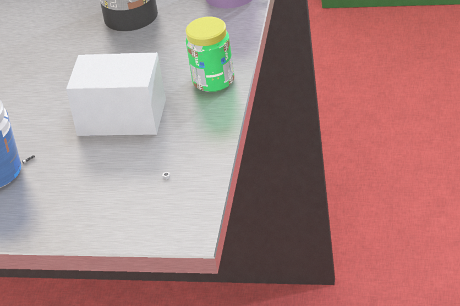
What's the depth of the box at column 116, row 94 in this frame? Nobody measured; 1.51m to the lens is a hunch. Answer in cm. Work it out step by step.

True span ≈ 14.3 cm
Edges: (68, 96), (164, 93)
Span in the image = sqrt((164 - 68)^2 + (96 - 93)^2) = 96 px
Focal length ≈ 1380 px
Distance = focal length * true span / span in the image = 1380 * 14.3 / 96 = 205.6 cm
